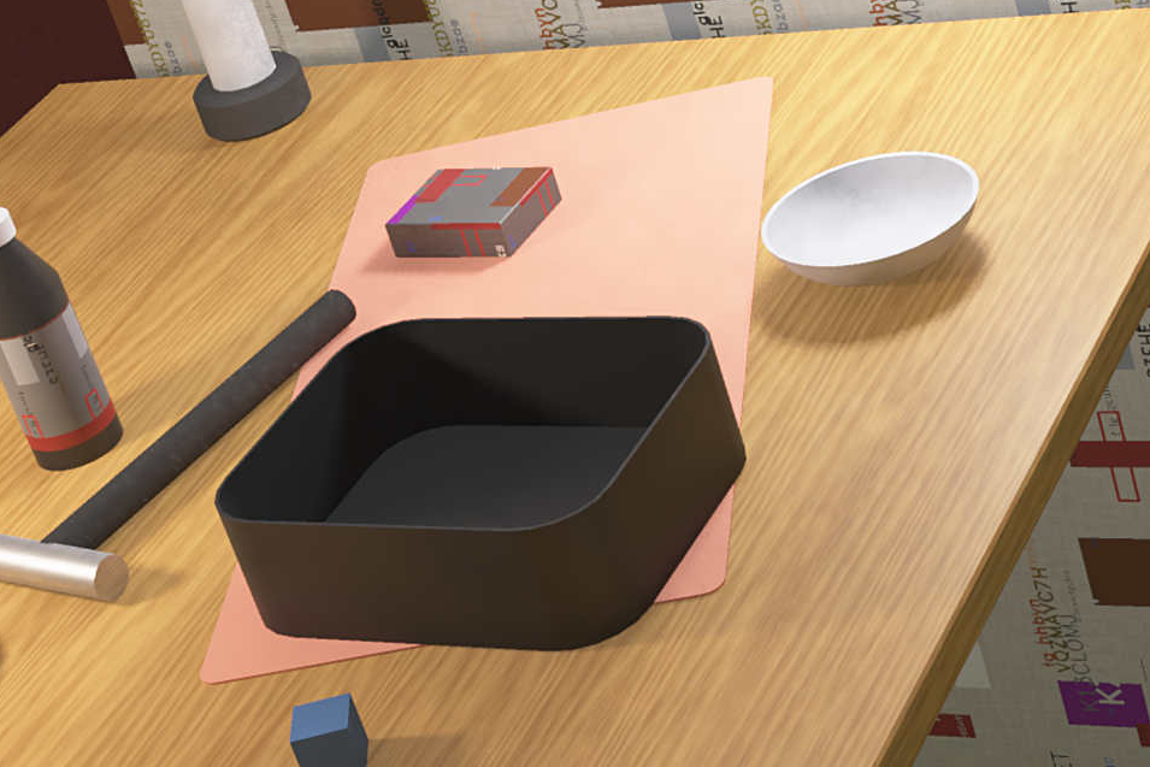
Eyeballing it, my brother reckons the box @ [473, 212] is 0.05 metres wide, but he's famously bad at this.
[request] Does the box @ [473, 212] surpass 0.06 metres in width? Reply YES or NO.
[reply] YES.
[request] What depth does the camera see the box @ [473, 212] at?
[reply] Around 1.99 metres.
